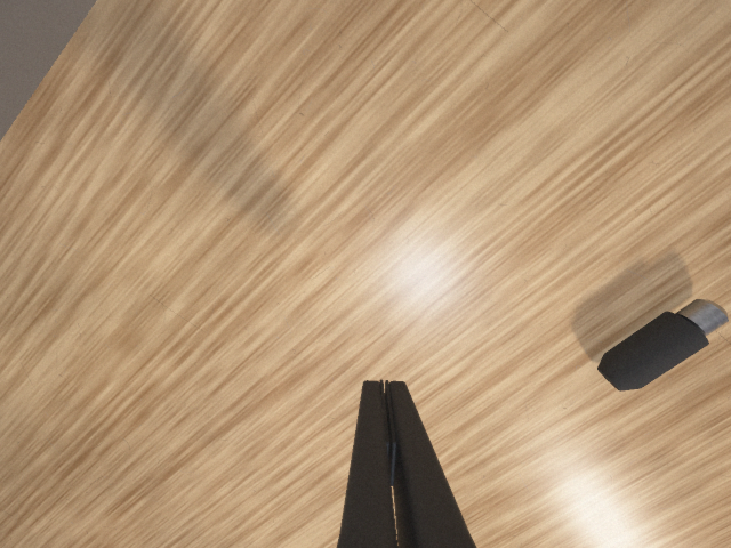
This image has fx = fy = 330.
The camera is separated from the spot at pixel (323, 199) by 0.148 meters.
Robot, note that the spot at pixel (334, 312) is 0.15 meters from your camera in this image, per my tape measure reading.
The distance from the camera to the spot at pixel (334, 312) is 0.15 meters.
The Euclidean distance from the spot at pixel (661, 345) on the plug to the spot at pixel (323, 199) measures 0.149 meters.
